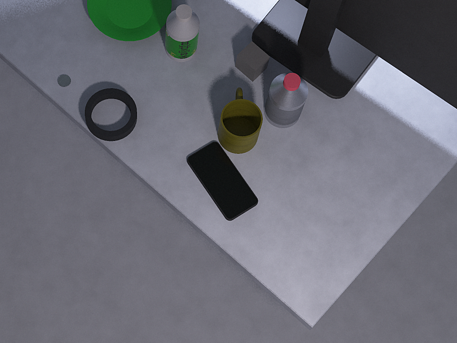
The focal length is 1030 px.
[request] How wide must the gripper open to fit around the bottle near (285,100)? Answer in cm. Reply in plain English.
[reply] The bottle near (285,100) measures 7 cm across.
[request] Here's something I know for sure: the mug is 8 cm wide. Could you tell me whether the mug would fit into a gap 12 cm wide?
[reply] yes
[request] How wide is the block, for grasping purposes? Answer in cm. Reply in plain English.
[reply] The width of the block is 6 cm.
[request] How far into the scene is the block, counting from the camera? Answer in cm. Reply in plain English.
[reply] The z-distance from the camera to the block is 201 cm.
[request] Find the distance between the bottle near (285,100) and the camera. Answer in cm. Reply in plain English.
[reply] The bottle near (285,100) has a depth from the camera of 192 cm.
